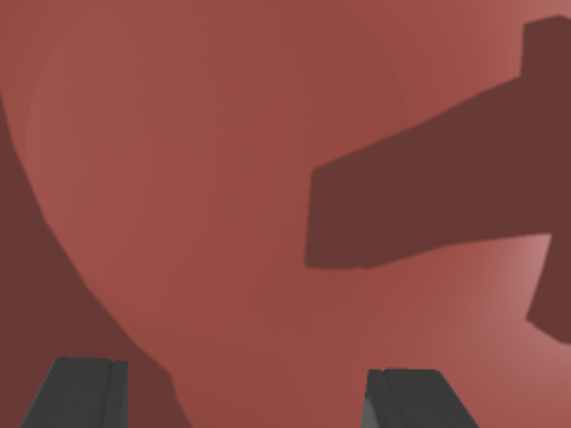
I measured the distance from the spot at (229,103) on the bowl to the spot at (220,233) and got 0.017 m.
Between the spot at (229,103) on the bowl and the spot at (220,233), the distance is 0.017 m.
